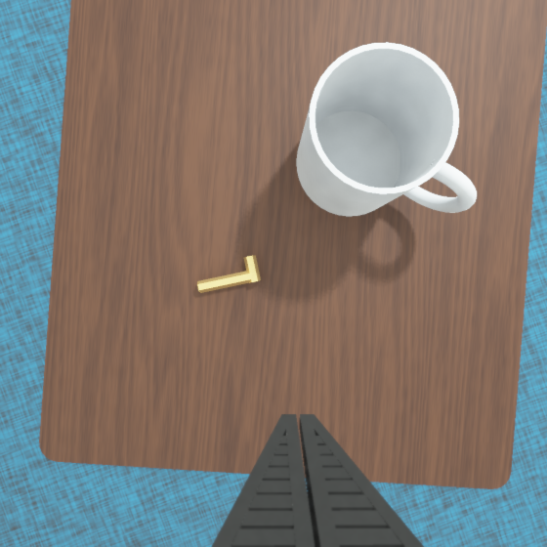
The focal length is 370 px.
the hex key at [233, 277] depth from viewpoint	269 mm
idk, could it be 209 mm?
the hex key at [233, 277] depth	269 mm
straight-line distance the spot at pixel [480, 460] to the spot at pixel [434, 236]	175 mm
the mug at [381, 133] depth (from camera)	275 mm
